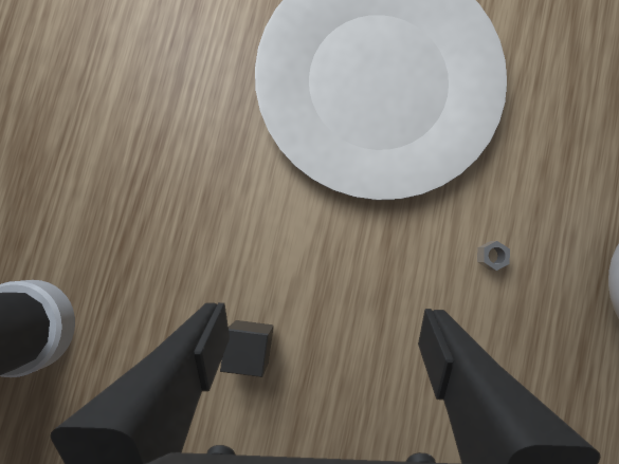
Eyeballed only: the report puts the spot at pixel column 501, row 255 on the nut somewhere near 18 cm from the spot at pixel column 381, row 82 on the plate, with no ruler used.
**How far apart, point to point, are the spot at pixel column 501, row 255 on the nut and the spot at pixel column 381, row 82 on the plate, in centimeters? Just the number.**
21.8

